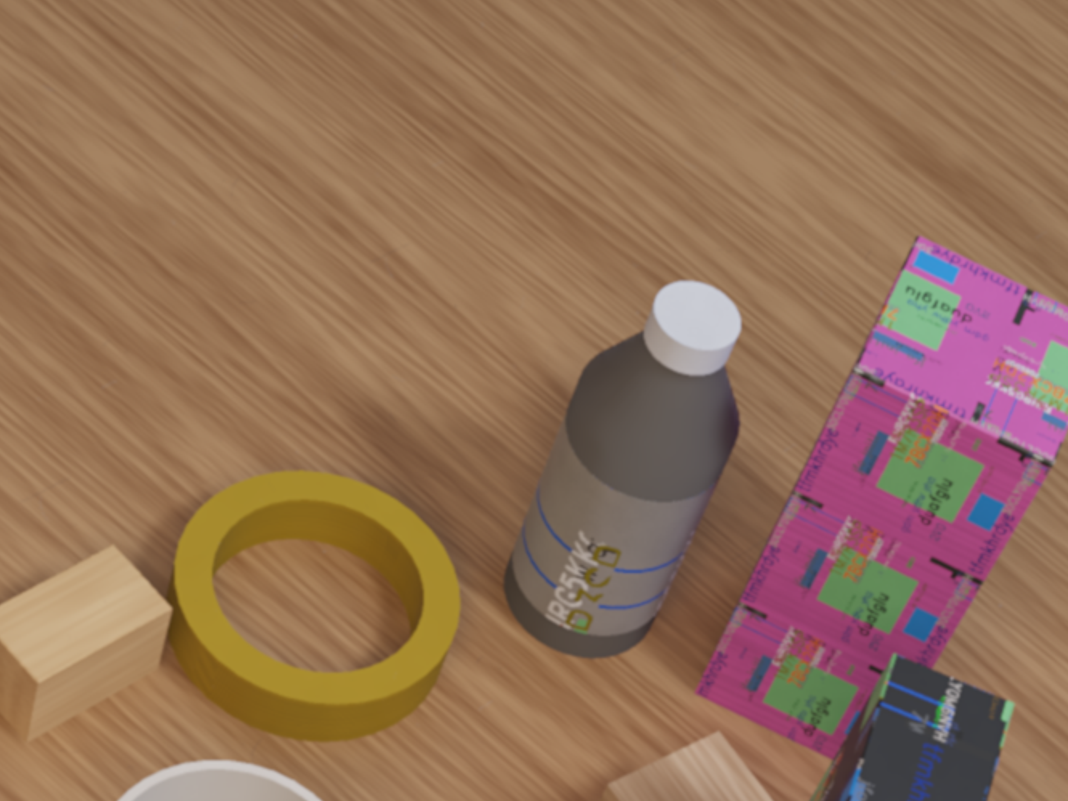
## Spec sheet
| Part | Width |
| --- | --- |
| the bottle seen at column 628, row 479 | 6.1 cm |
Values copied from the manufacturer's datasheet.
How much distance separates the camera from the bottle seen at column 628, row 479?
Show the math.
Actual size = 6.1 cm (as stated)
Opposite edges: (556, 438), (709, 499)
Apparent size = √((709 - 556)² + (499 - 438)²) = 165 px
Focal length ≈ 3050 px
Distance from the camera = focal length × actual size / apparent size = 3050 × 6.1 / 165 = 112.8 cm
